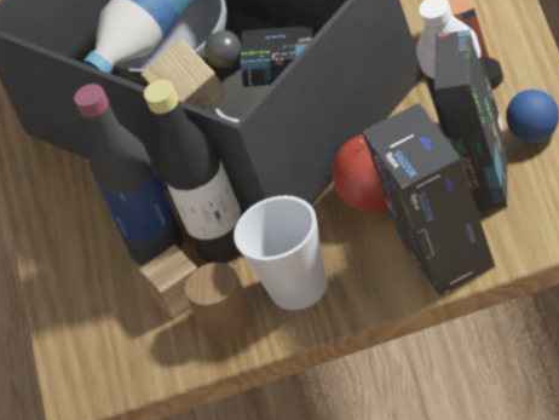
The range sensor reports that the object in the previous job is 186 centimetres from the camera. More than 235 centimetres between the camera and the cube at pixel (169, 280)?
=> Yes
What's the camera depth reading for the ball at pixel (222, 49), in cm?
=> 298 centimetres
